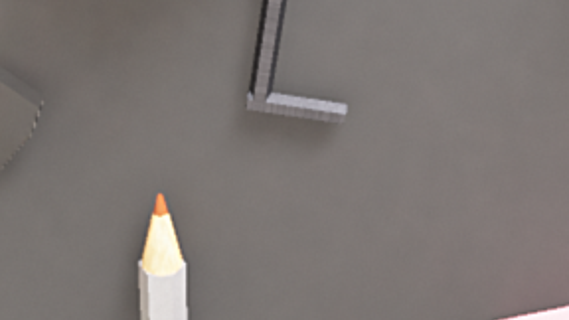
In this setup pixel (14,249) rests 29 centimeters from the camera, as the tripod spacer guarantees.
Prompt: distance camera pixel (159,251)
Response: 27.8 centimeters

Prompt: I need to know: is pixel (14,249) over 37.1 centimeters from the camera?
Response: no

